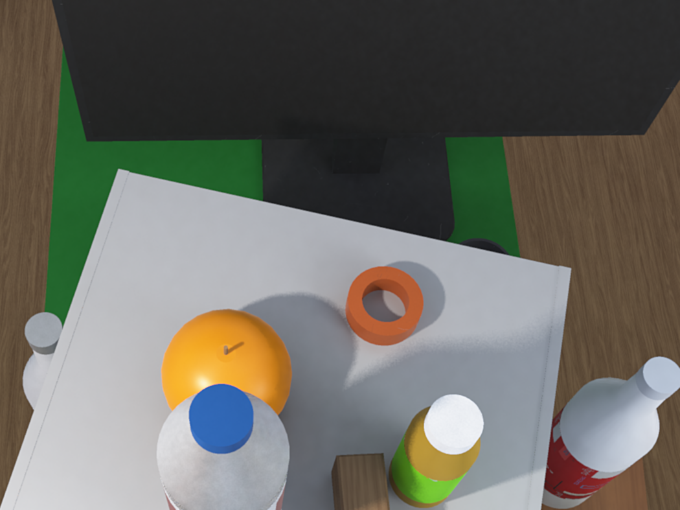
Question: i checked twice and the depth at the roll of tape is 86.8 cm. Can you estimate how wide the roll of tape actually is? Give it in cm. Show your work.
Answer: Depth ≈ 86.8 cm (as stated)
Endpoints: (348, 295), (419, 316)
Apparent size = √((419 - 348)² + (316 - 295)²) = 74 px
Focal length ≈ 1050 px
Physical size = depth · apparent size / focal length = 86.8 · 74 / 1050 = 6.1 cm
